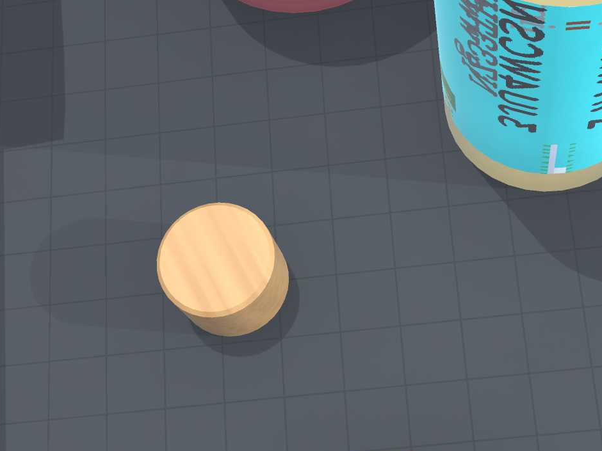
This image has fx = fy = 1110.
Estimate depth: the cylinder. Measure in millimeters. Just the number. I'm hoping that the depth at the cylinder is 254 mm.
322
